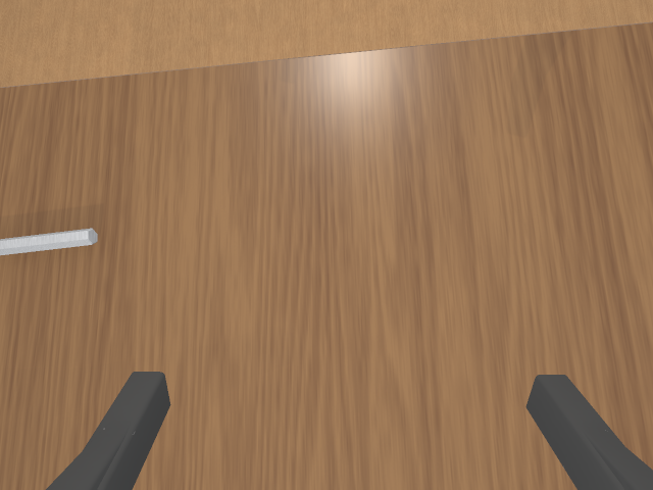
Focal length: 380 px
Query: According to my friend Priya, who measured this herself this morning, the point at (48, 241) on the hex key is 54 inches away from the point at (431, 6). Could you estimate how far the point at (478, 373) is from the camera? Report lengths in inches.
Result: roughly 6.2 inches
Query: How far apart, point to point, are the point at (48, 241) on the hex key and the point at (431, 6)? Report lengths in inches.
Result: 54 inches
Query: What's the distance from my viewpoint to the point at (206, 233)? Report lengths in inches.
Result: roughly 7.2 inches
